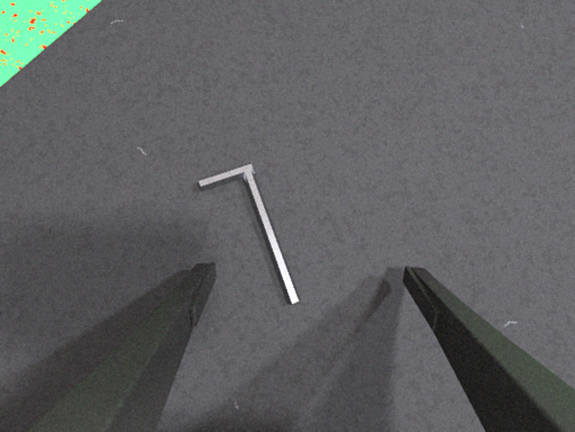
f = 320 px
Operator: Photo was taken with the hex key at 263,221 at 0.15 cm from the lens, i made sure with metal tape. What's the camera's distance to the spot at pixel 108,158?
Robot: 0.164 m
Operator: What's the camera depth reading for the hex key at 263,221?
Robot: It looks closer to 0.155 m, so I'd double-check that 0.15 cm.
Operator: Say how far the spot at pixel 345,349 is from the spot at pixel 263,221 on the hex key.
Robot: 0.071 m
